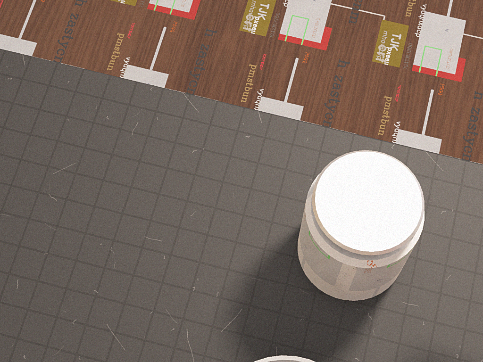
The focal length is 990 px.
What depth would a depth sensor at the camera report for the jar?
0.659 m
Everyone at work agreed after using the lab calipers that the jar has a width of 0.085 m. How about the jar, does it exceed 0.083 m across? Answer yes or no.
yes
